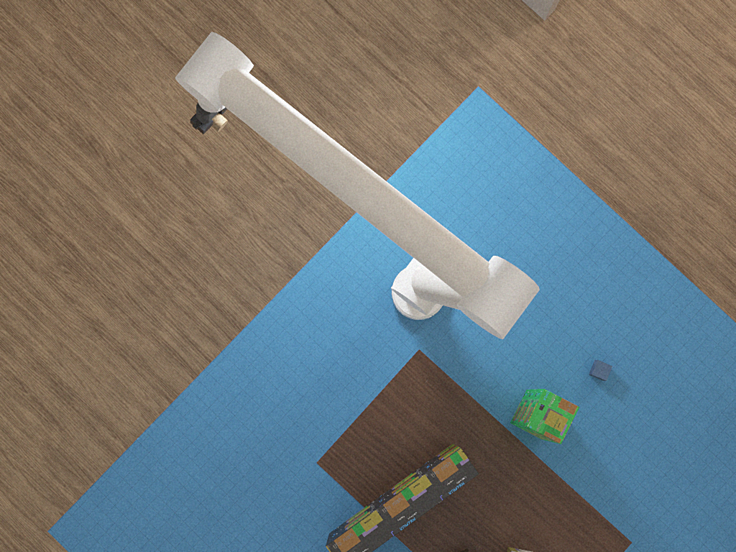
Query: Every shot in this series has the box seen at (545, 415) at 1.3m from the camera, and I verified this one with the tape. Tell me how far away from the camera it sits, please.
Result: 1.3m
